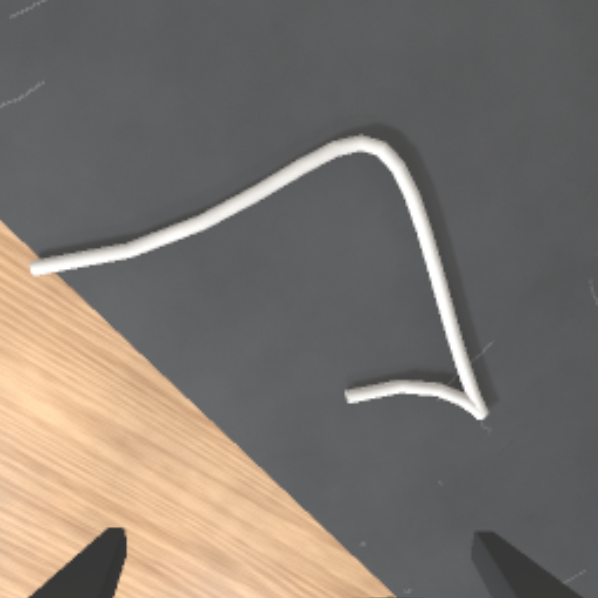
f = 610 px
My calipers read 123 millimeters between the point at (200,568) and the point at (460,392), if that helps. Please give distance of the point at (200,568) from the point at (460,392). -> It comes to 123 millimeters.
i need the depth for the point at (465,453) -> That's 235 millimeters.
